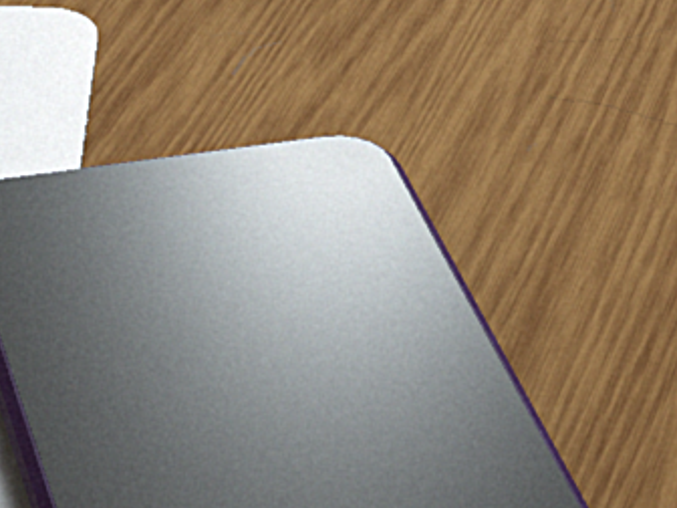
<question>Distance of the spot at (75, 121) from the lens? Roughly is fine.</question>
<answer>About 50 cm</answer>
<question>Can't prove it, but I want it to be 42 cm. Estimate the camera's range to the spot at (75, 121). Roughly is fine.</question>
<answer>About 50 cm</answer>
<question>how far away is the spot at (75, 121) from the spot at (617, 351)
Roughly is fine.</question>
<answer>About 10 cm</answer>
